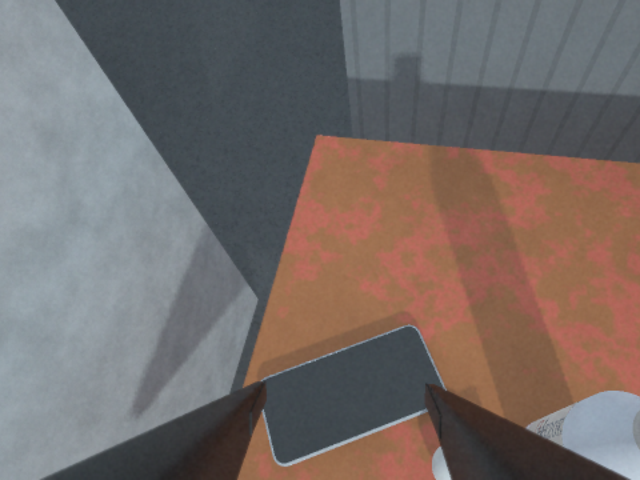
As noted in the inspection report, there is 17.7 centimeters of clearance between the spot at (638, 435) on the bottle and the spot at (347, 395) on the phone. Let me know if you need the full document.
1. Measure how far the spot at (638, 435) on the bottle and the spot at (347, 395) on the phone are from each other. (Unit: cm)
17.7 centimeters.
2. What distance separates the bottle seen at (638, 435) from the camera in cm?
16 centimeters.
